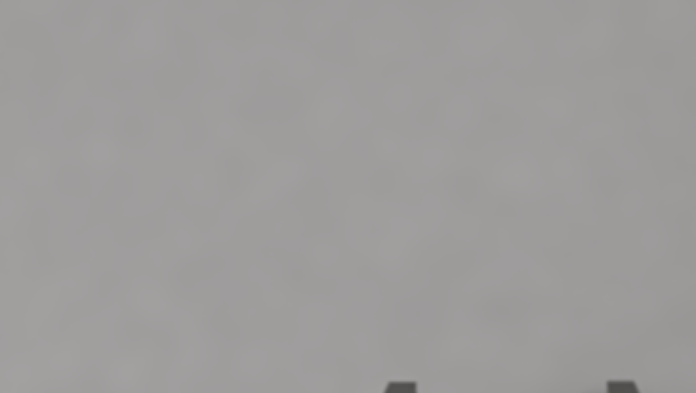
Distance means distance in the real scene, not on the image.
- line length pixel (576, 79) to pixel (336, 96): 9.5 cm.
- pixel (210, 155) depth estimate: 31.7 cm.
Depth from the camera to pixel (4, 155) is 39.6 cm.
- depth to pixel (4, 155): 39.6 cm.
